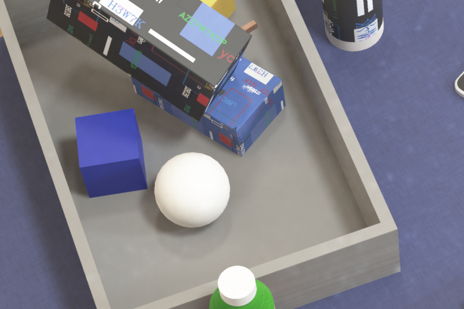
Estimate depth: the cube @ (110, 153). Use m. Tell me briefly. Approximately 1.78 meters.
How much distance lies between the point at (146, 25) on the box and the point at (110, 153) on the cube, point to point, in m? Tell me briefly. approx 0.13 meters
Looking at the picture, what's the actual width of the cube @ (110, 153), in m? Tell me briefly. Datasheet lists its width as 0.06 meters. According to the information above, 0.06 meters.
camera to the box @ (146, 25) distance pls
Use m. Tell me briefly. That's 1.79 meters.
